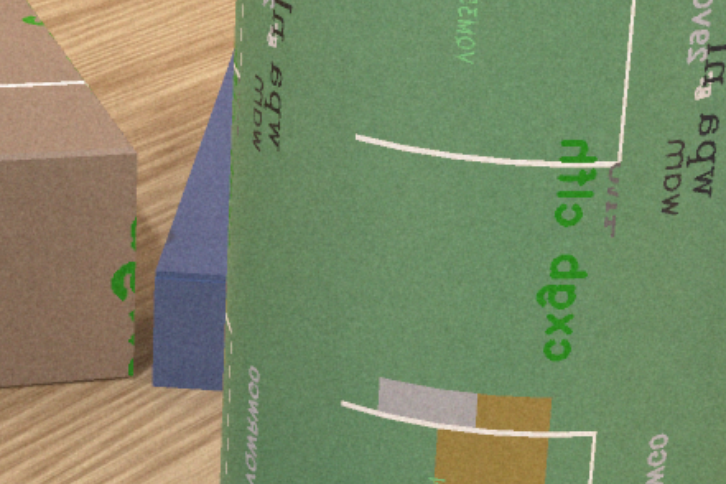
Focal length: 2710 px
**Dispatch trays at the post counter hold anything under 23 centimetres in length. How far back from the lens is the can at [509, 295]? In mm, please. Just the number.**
286

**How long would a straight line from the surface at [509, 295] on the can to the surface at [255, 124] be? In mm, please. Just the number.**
36

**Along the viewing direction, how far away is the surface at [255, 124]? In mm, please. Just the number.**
300

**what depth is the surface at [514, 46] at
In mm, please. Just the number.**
277

